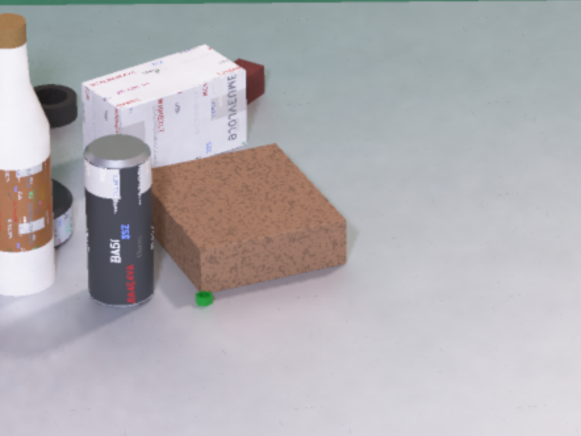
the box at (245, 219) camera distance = 307cm
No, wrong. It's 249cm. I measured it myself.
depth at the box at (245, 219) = 249cm
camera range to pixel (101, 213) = 242cm
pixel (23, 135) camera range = 242cm
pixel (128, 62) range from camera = 277cm
